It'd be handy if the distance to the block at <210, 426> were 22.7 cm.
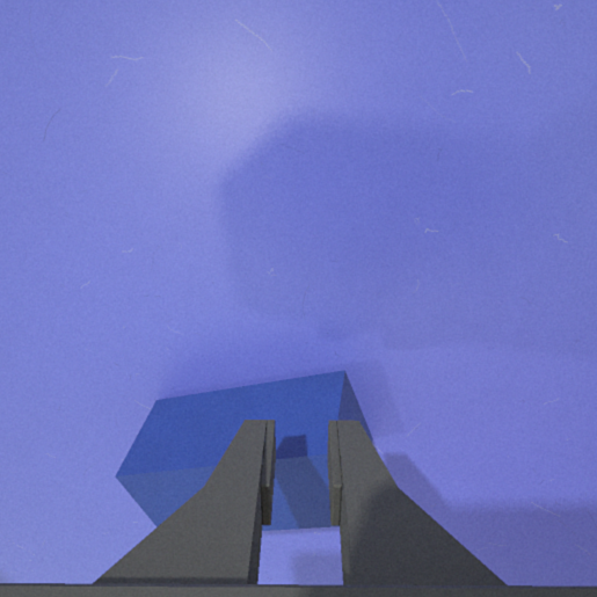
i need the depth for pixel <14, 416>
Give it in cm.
23.9 cm
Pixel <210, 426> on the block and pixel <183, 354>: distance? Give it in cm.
2.9 cm
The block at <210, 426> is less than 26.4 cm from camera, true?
Yes
